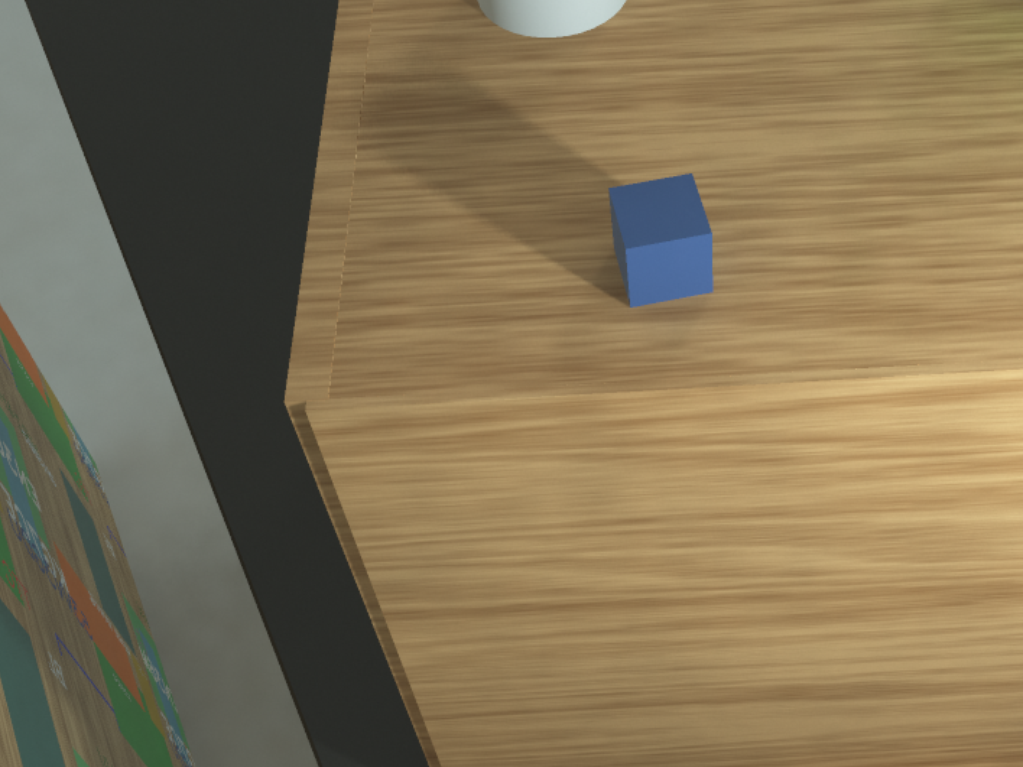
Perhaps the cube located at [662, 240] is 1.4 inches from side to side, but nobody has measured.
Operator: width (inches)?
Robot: 1.2 inches
